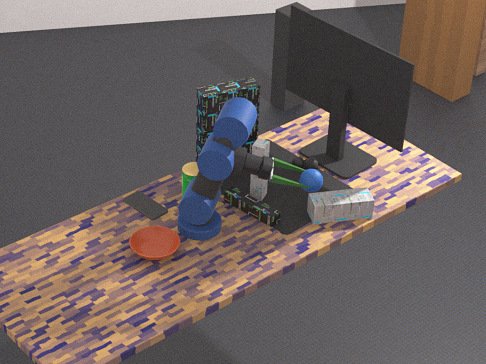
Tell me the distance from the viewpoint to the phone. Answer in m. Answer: 3.48 m
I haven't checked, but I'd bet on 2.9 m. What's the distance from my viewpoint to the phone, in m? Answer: 3.48 m
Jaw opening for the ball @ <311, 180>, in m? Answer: 0.06 m
